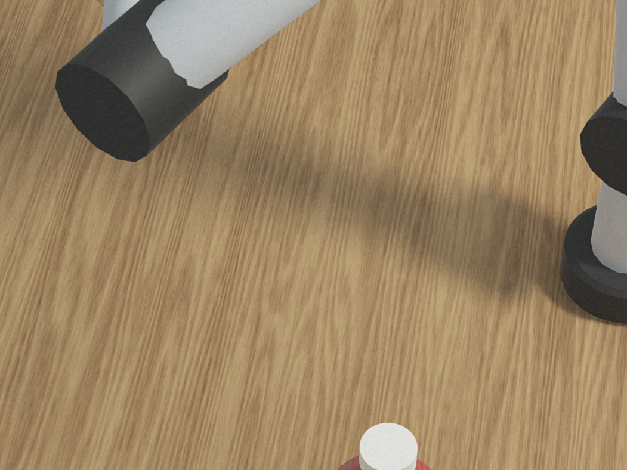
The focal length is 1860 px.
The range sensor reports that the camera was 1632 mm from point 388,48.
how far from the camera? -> 1632 mm.
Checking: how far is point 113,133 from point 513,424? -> 417 mm.
